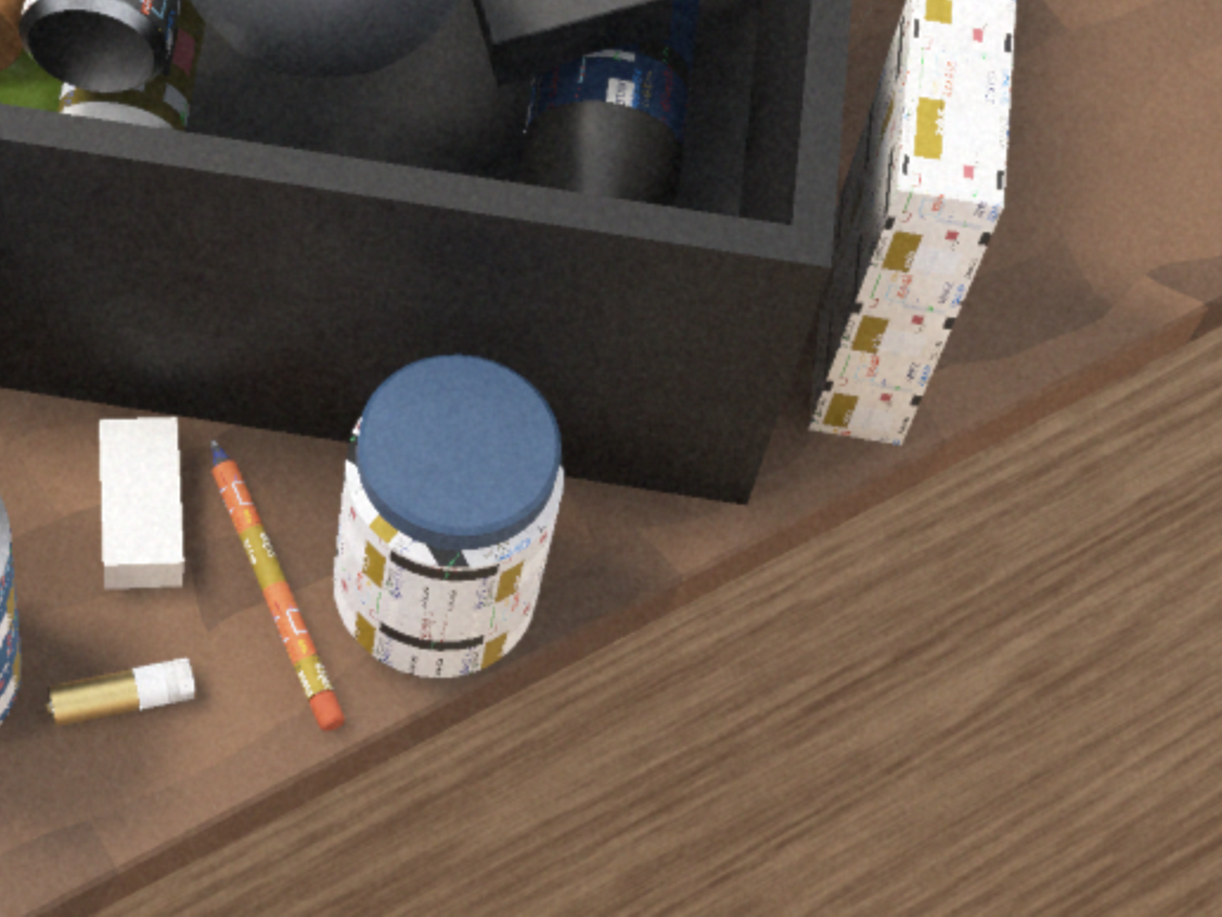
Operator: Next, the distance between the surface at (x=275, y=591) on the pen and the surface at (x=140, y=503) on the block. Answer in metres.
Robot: 0.057 m.
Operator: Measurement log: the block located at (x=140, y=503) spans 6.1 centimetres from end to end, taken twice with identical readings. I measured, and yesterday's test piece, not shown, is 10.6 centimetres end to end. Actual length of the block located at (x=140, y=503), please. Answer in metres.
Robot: 0.061 m.
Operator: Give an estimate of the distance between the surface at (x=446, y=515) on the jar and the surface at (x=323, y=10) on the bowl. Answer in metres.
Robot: 0.173 m.
